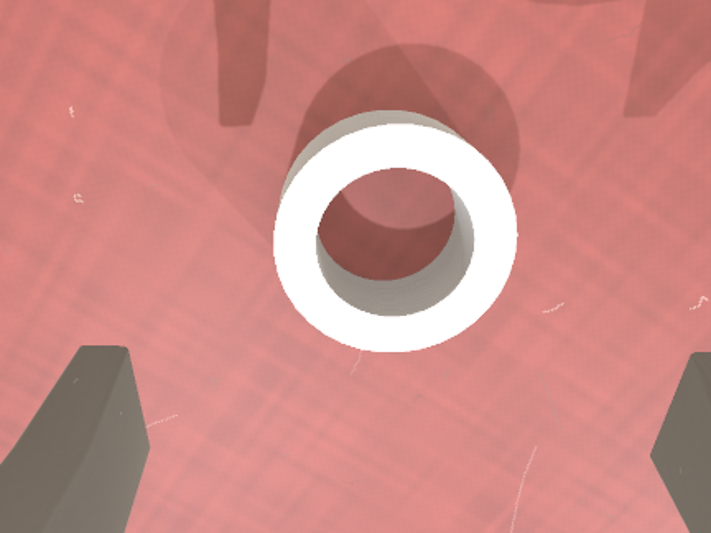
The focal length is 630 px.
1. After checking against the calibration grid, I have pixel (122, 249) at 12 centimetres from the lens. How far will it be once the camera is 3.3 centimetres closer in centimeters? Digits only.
8.7
